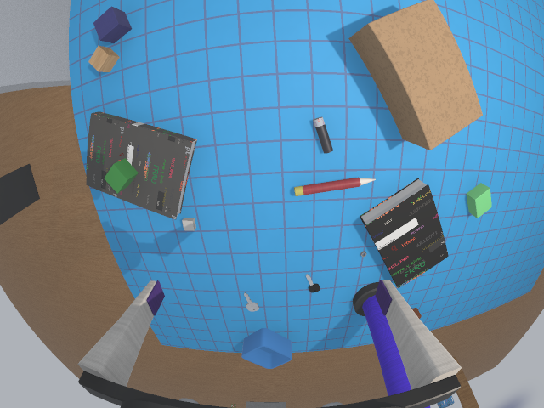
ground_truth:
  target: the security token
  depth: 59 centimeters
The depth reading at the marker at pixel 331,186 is 34.5 centimeters.
